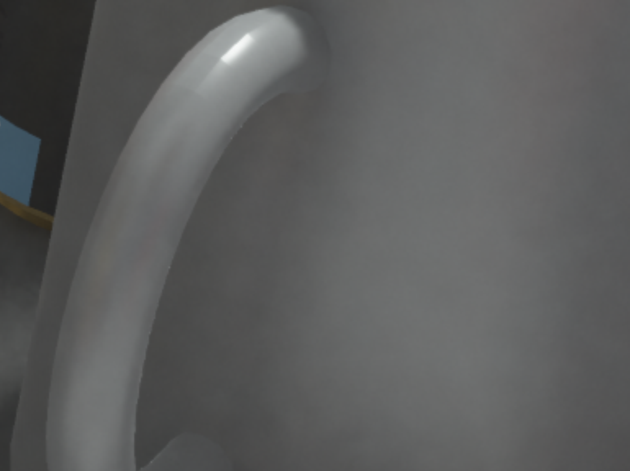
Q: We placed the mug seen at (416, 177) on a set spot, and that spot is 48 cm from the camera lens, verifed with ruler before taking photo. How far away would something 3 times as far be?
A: 144 cm
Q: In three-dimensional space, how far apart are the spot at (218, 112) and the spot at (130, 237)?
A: 2 cm
